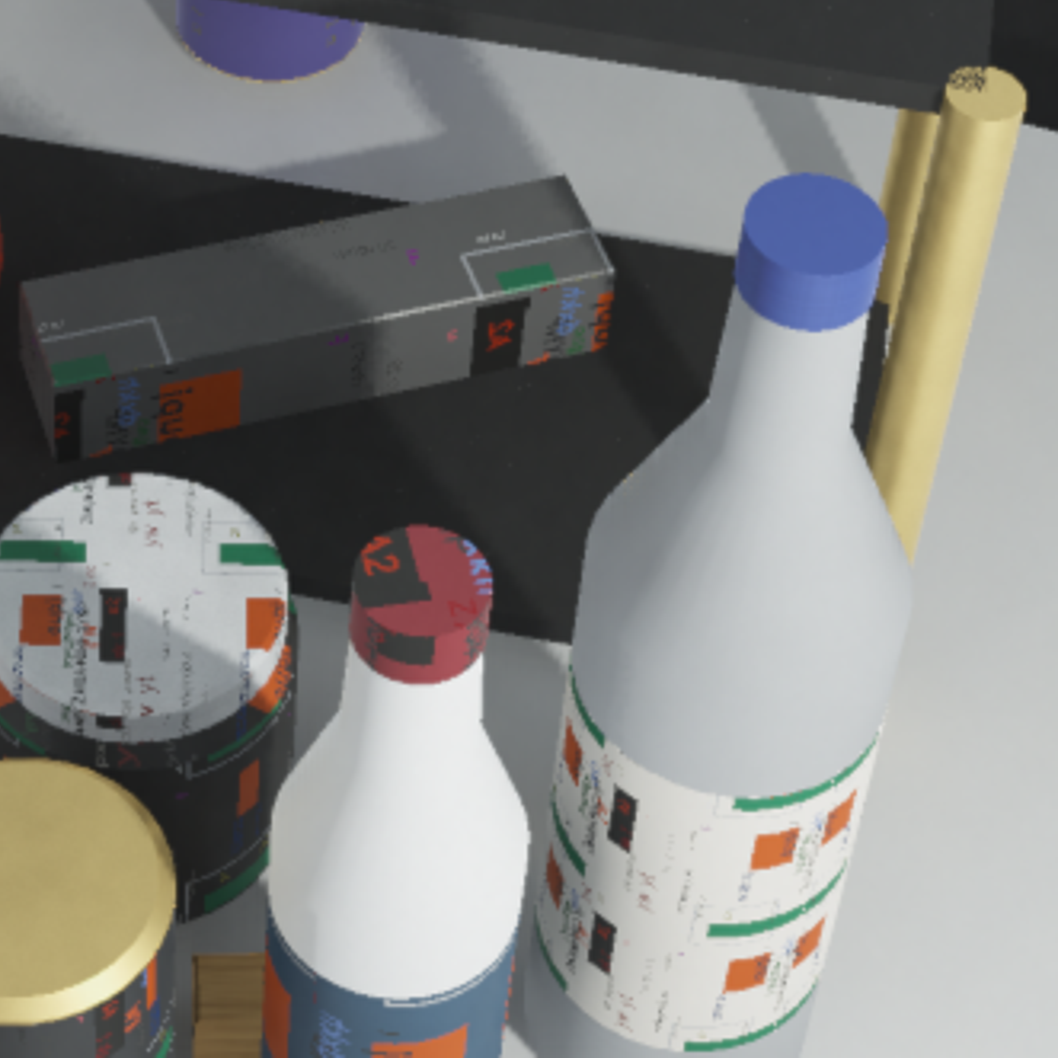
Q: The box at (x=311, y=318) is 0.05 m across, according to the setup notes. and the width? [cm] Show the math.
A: True span: about 5.0 cm (given)
Answer: 5.0 cm
